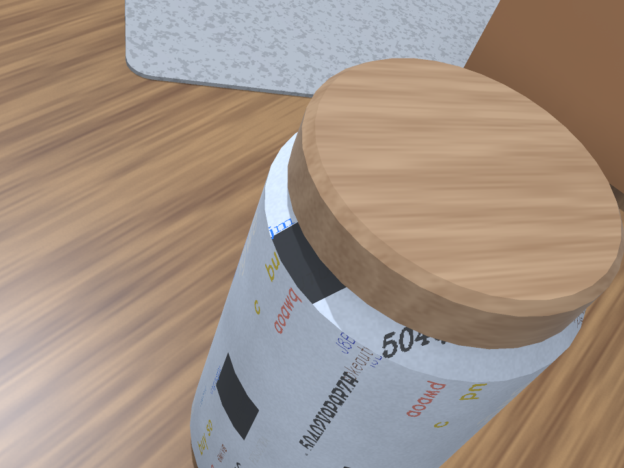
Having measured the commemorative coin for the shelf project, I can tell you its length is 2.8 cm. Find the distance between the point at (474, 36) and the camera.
About 43.1 cm.
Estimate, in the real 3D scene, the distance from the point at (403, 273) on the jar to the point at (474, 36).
About 35.4 cm.
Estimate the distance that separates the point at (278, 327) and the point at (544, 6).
About 27.7 cm.
